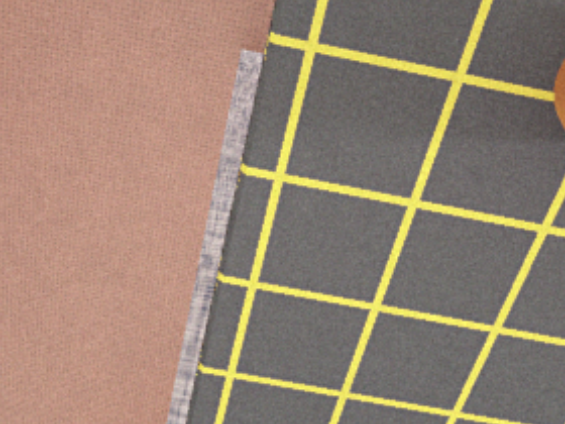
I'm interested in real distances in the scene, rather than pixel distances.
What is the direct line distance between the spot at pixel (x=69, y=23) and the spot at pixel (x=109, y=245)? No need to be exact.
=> 40 centimeters
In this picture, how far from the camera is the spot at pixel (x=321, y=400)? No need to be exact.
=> 34 centimeters
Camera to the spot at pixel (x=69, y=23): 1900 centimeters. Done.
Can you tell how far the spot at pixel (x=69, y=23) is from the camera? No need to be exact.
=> Roughly 102 centimeters. The 1900 centimeters figure must have the wrong number or unit.
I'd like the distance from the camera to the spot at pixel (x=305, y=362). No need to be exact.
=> 32 centimeters
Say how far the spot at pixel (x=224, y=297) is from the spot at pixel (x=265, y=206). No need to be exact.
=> 5 centimeters
